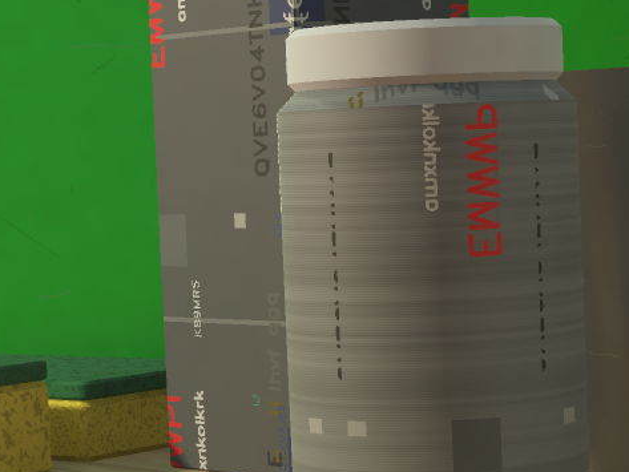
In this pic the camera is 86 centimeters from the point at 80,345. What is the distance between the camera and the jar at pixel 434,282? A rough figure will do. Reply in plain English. The camera is 44 centimeters from the jar at pixel 434,282.
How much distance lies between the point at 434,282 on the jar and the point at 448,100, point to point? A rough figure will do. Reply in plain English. It comes to 3 centimeters.
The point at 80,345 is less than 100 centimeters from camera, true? yep
